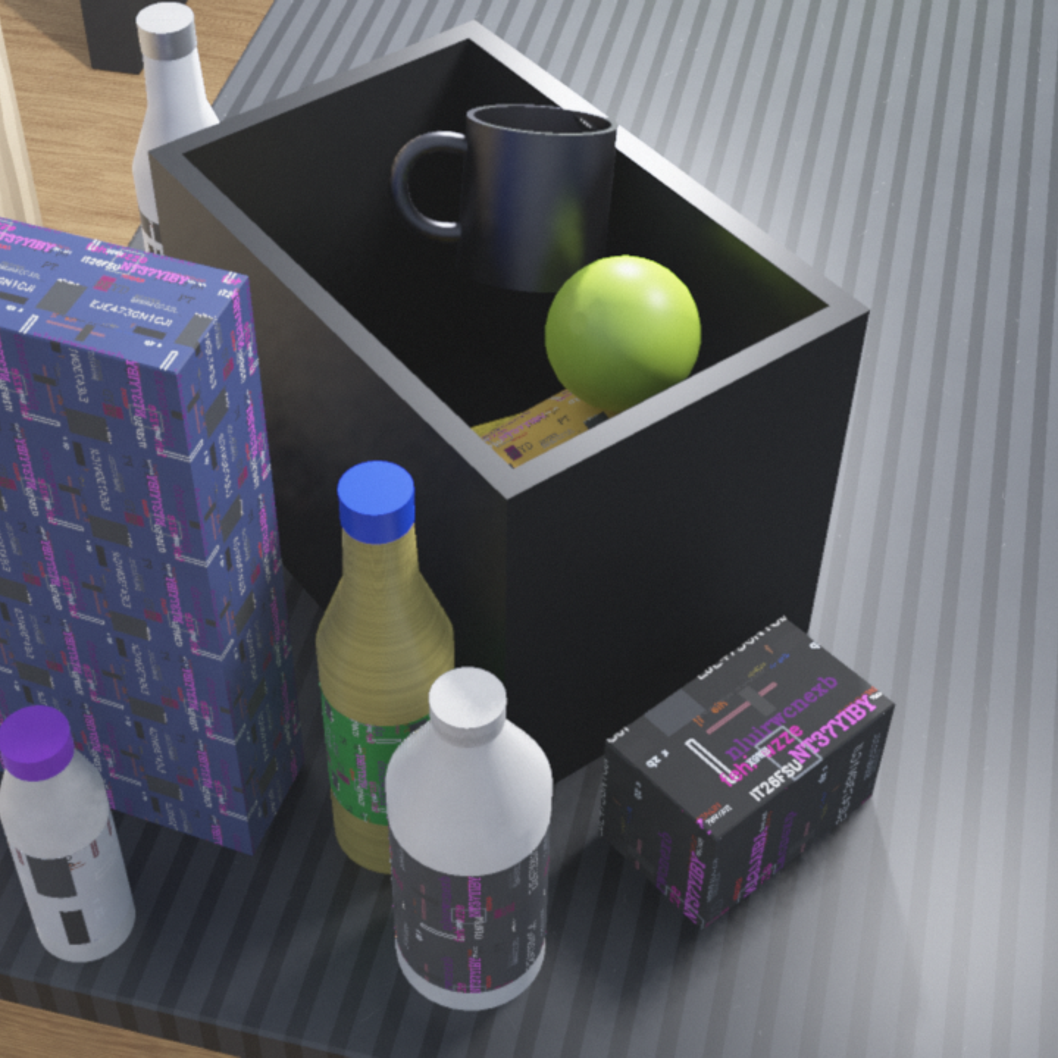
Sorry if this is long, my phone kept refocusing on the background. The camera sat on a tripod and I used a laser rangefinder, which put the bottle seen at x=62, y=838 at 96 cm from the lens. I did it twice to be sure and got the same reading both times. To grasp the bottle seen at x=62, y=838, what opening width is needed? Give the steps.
Distance = 96.0 cm (your figure)
Opposite edges: (9, 846), (113, 820)
Size in pixels = √((113 − 9)² + (846 − 820)²) = 107 px
Focal length ≈ 1880 px
Real size = distance × size in pixels ÷ focal length = 96.0 × 107 ÷ 1880 = 5.5 cm
